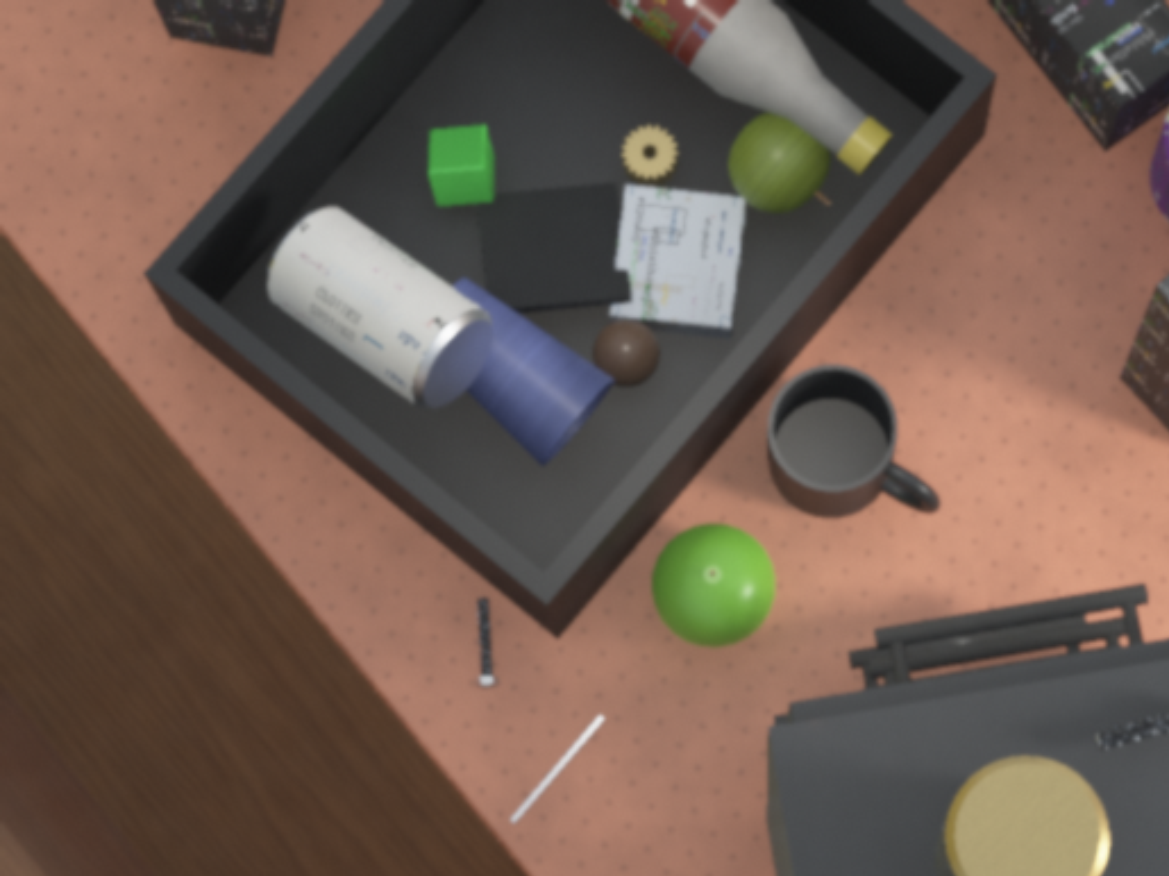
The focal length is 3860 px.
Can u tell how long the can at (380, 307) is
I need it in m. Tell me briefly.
Around 0.13 meters, longest side.
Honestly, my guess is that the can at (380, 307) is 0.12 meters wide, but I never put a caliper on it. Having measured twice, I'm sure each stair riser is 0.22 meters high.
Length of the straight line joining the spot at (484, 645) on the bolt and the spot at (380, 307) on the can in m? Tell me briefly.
About 0.22 meters, straight-line.
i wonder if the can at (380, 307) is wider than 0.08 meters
no
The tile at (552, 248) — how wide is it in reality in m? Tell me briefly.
Just about 0.08 meters.
